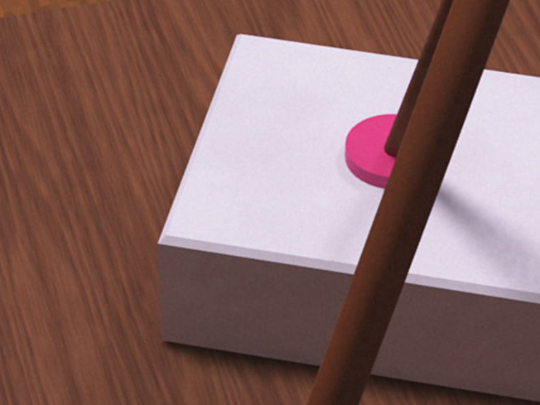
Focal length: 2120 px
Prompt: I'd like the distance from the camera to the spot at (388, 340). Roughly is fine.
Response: Roughly 63 centimetres

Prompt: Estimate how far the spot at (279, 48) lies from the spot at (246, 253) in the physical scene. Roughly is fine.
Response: Roughly 10 centimetres

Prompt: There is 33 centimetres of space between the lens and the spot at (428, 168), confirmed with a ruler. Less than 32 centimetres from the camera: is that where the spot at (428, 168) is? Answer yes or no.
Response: No

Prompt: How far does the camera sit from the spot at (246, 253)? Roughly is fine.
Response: Roughly 65 centimetres

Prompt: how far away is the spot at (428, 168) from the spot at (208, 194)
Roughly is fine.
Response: Roughly 34 centimetres

